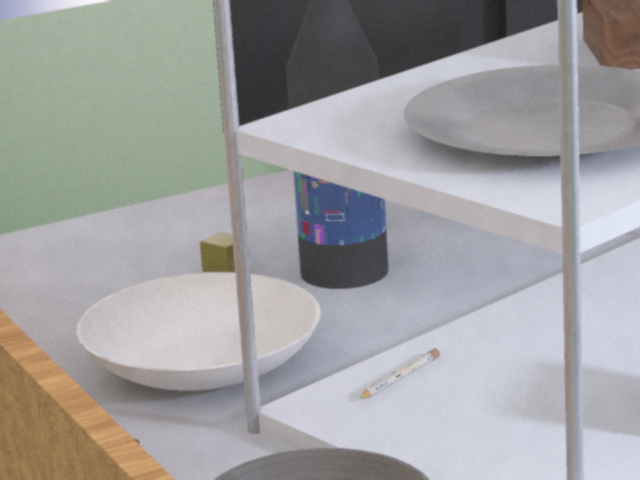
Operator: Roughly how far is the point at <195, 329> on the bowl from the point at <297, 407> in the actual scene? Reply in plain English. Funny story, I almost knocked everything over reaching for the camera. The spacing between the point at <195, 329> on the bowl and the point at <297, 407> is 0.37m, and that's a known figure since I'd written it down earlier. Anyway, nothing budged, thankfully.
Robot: I get 0.37m.
